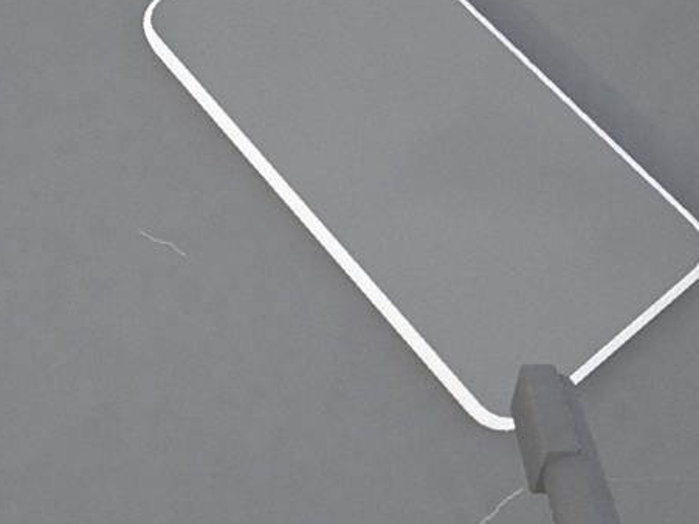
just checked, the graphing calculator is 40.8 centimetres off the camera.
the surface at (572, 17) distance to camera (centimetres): 22.5
